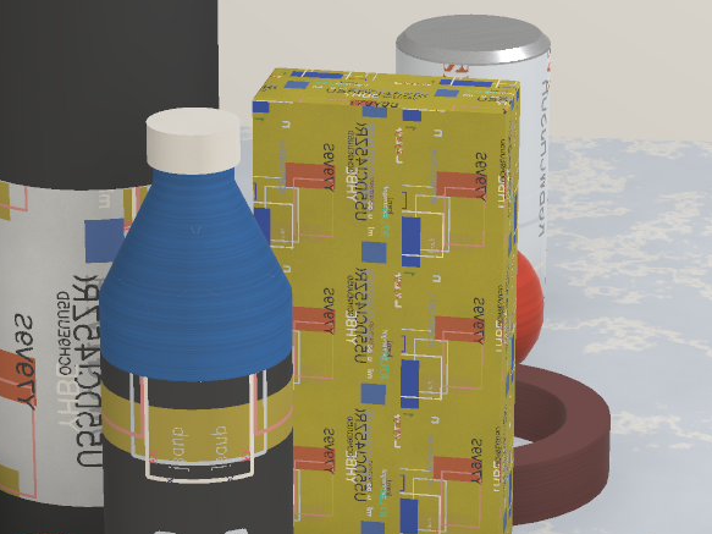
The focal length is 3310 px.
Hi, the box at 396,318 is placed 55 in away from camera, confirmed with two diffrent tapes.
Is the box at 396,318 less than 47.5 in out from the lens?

no

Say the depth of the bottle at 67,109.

52.7 in

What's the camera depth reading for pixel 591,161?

78.6 in

